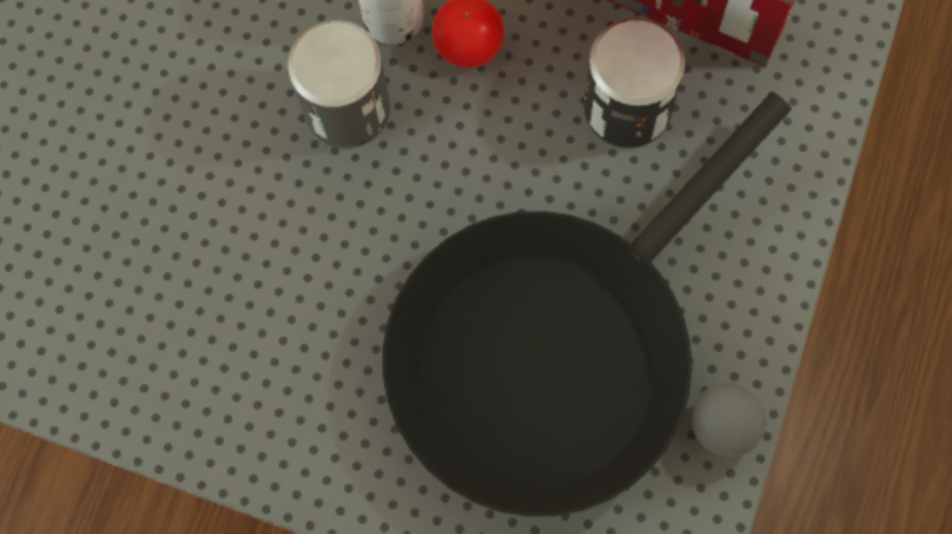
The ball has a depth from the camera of 118.6 cm.
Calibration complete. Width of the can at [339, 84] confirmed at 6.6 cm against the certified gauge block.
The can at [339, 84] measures 6.6 cm across.
